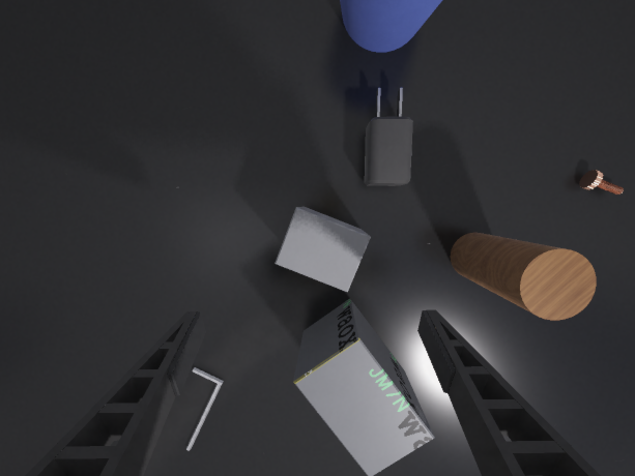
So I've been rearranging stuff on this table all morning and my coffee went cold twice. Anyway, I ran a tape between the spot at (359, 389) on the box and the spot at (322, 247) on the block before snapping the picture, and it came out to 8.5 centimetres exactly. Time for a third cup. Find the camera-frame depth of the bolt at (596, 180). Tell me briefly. Depth: 21.1 centimetres.
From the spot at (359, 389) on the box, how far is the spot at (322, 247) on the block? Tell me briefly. 8.5 centimetres, going by the figure you gave.
